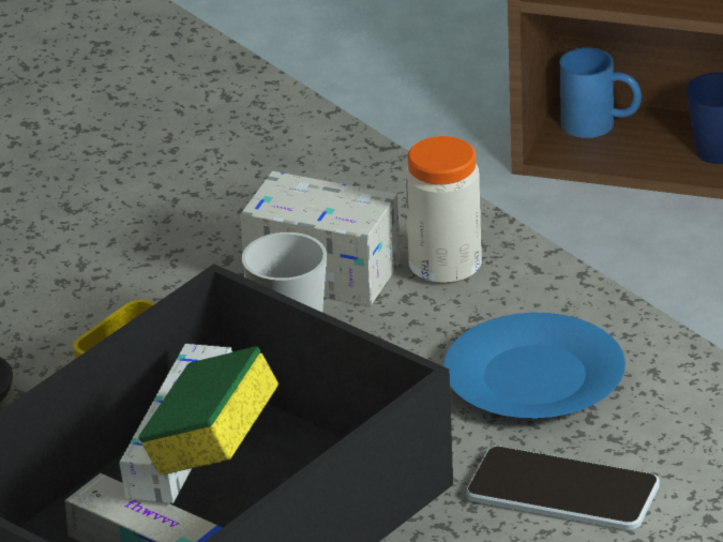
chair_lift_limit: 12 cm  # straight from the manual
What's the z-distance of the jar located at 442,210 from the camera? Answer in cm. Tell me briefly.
Roughly 404 cm from the viewpoint.

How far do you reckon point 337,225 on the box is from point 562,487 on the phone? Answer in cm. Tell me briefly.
Somewhere around 36 cm.

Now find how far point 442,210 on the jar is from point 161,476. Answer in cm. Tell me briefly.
I get 43 cm.

